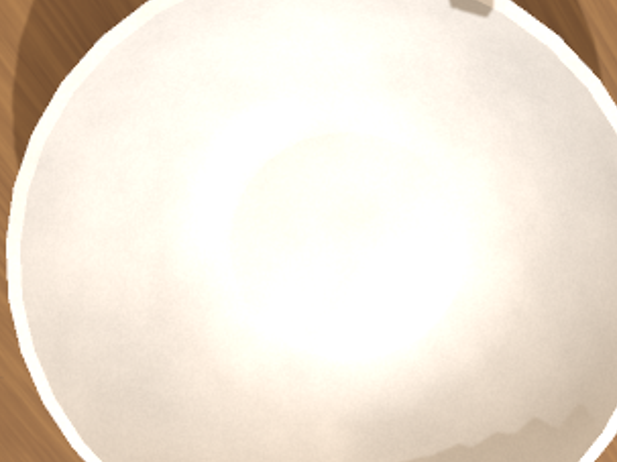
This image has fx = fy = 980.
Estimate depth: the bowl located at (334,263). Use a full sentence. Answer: The distance from the camera to the bowl located at (334,263) is 0.257 m.
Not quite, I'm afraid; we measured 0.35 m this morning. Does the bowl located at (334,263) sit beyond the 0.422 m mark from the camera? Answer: No
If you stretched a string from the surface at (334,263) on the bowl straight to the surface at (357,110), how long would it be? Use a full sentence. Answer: The vector from the surface at (334,263) on the bowl to the surface at (357,110) has a length of 0.054 m.
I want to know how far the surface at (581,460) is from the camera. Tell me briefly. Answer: The surface at (581,460) is at a depth of 0.305 m.
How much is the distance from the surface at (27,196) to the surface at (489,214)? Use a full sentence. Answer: Measured point to point, the surface at (27,196) and the surface at (489,214) are 0.149 m apart.
